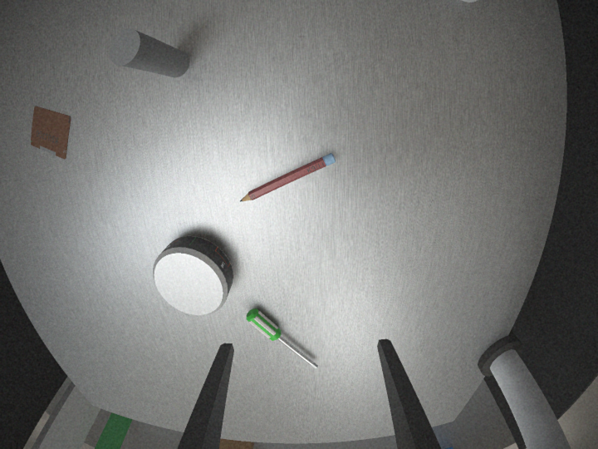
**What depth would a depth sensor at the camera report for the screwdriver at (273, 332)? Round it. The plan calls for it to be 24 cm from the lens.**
30 cm.

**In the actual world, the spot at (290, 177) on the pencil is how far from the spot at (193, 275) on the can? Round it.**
13 cm.

